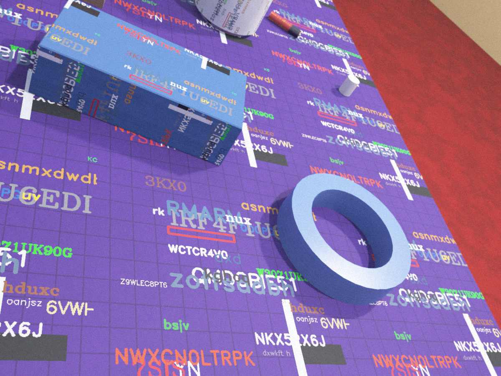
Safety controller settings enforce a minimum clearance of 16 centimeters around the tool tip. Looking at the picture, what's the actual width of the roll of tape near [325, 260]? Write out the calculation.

Distance ~ 38.3 cm
Endpoints: (292, 189), (392, 289)
Size in pixels = sqrt((392 - 292)**2 + (289 - 189)**2) = 141 px
Focal length ~ 500 px
Real size = distance * size in pixels / focal length = 38.3 * 141 / 500 = 10.8 cm
